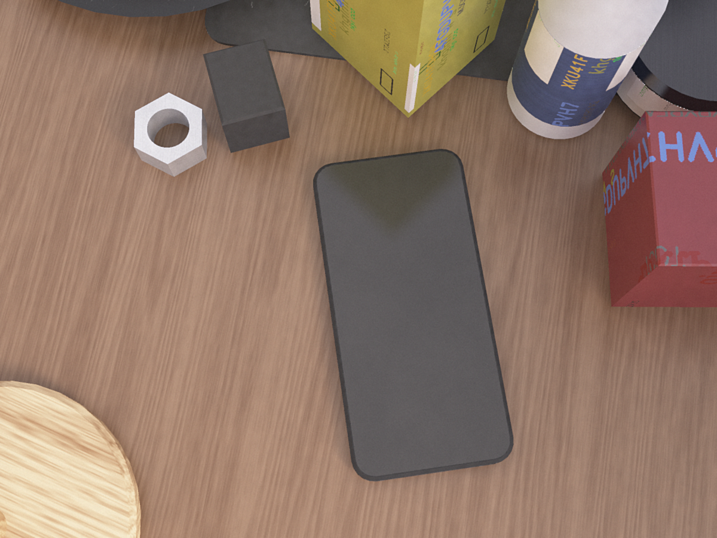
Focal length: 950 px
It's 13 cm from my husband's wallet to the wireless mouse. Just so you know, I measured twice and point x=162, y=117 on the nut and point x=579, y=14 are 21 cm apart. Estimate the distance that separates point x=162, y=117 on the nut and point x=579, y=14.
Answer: 21 cm
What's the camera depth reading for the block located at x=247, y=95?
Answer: About 44.6 cm
